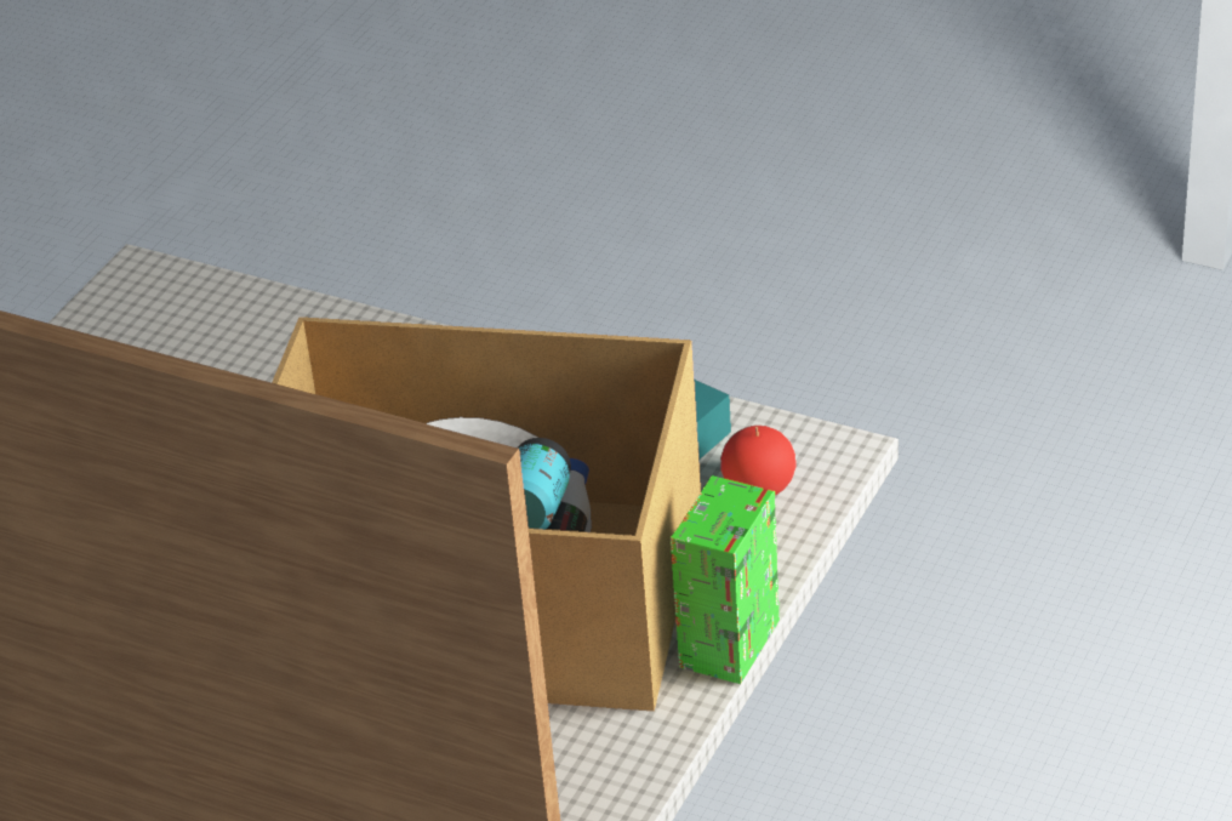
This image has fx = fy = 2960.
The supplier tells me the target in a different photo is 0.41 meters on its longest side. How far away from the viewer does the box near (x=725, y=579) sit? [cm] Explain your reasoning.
Actual span ≈ 19.8 cm
Opposite edges: (721, 478), (728, 680)
Span in pixels = √((728 − 721)² + (680 − 478)²) = 202 px
Depth = focal length × actual span ÷ span in pixels = 2960 × 19.8 ÷ 202 = 290.1 cm
